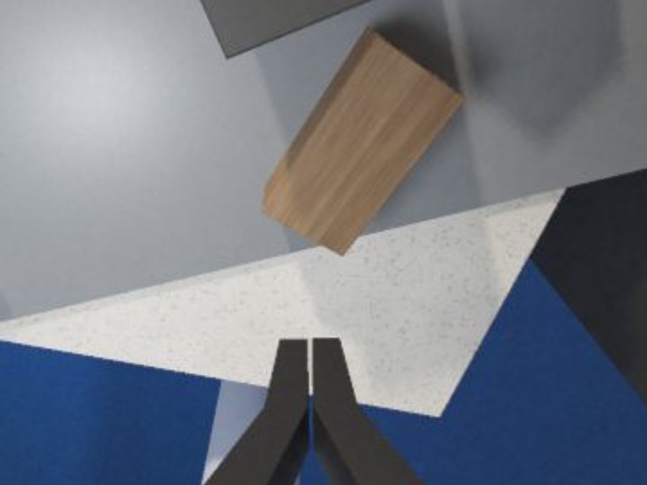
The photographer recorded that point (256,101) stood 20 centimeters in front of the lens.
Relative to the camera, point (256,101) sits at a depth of 20 centimeters.
